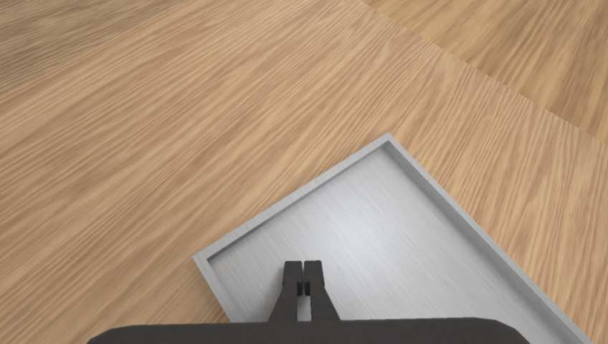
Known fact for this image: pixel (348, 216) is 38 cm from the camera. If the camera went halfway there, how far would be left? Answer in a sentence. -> It works out to 19 cm.
